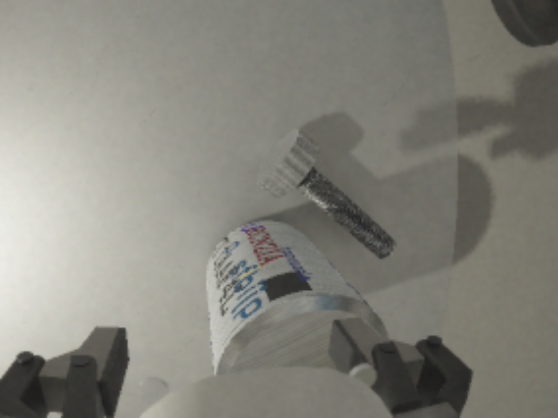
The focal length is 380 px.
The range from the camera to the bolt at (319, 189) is 8 inches.
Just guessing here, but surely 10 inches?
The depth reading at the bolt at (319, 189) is 8 inches.
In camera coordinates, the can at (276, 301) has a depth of 5 inches.
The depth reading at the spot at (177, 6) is 8 inches.
